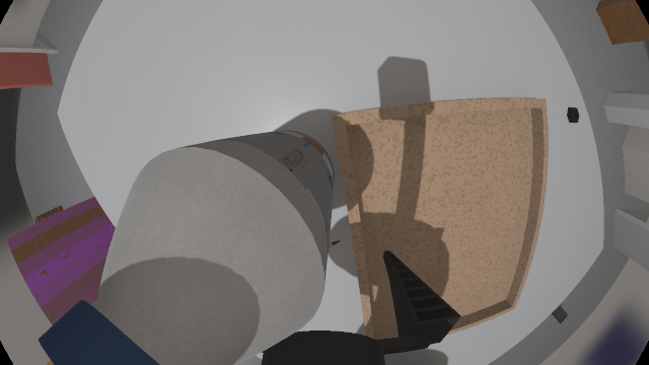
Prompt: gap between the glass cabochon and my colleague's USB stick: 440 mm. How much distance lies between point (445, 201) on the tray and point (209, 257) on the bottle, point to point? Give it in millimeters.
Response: 170 mm.

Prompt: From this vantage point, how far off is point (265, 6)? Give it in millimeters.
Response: 131 mm.

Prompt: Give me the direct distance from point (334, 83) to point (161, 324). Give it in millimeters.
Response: 156 mm.

